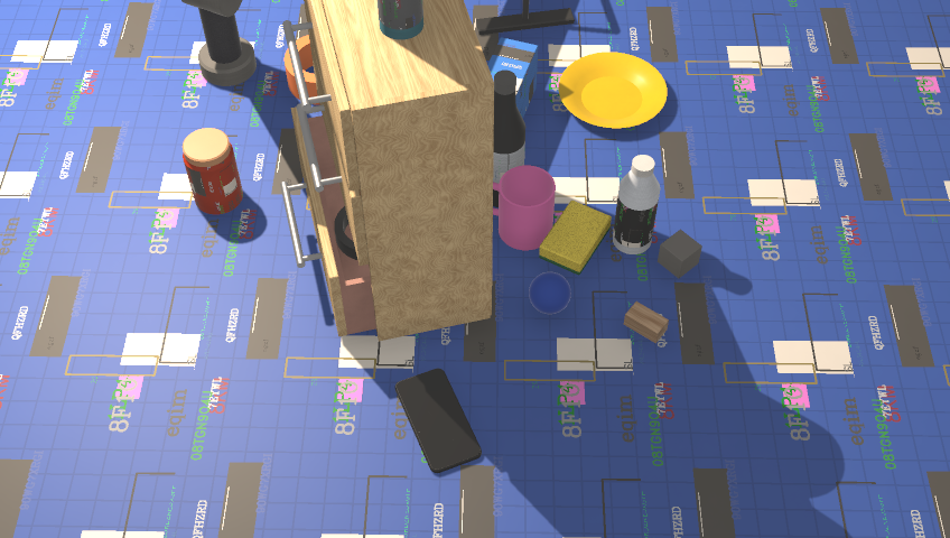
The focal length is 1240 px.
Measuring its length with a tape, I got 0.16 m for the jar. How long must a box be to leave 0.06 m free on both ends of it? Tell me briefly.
That comes to 0.28 m.

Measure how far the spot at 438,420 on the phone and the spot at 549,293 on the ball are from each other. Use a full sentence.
The Euclidean distance from the spot at 438,420 on the phone to the spot at 549,293 on the ball measures 0.29 m.

